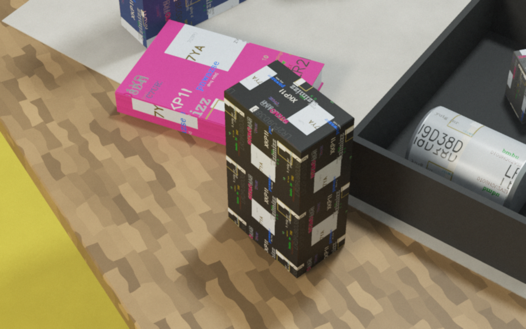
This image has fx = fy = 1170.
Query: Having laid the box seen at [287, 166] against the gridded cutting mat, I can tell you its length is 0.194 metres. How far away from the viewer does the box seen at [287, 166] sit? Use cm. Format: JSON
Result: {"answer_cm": 97.2}
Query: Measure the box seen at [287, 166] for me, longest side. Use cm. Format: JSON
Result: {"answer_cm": 19.4}
